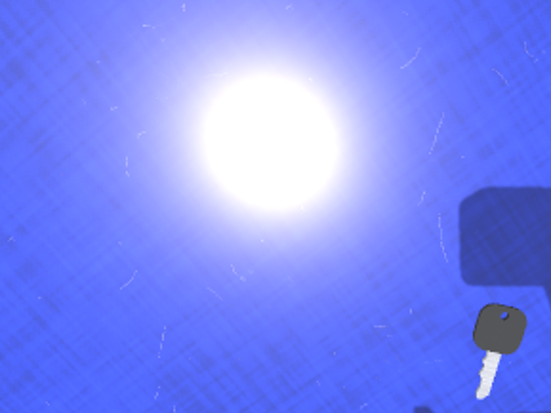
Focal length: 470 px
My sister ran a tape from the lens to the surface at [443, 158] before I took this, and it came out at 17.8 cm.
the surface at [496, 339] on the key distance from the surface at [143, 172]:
15.5 cm
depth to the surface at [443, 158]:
17.8 cm
